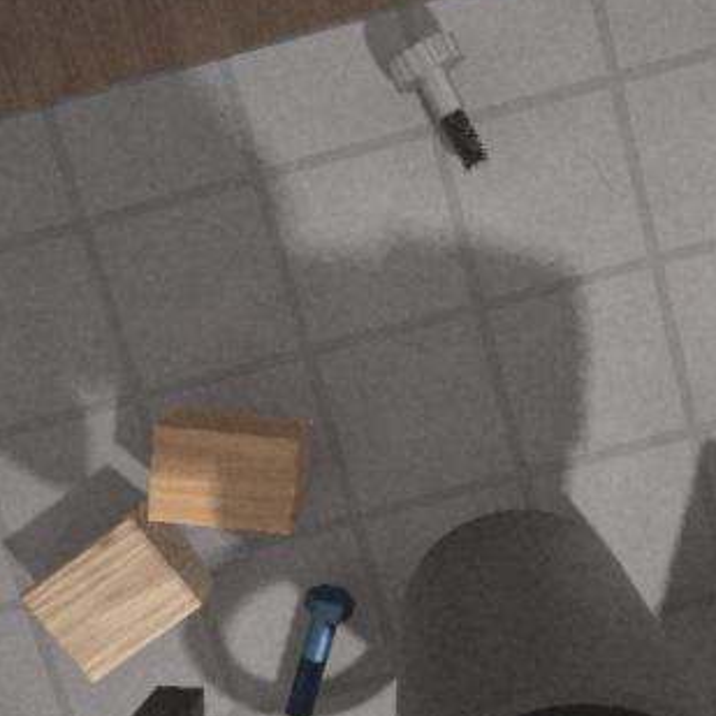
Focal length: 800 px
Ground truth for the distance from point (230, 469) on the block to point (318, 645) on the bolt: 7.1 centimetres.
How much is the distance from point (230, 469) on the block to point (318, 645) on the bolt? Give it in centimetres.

7.1 centimetres

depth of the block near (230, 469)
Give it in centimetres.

About 24.3 centimetres

